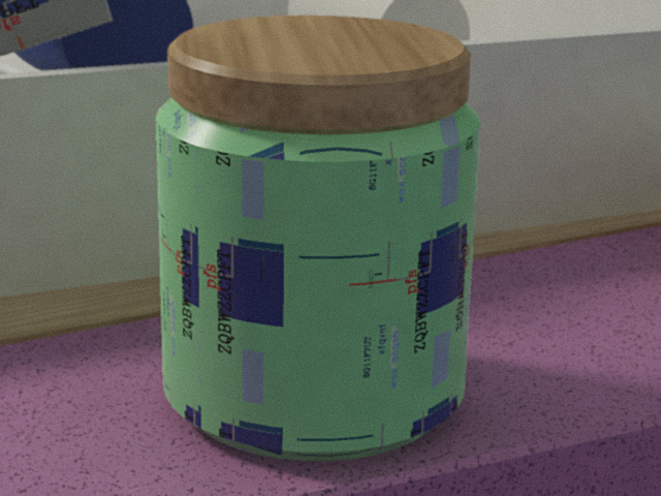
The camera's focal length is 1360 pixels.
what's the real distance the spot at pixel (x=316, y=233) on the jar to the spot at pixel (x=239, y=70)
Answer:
approximately 4.4 cm
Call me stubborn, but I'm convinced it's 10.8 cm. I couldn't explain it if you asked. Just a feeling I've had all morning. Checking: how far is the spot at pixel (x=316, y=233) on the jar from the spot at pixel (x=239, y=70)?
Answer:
approximately 4.4 cm
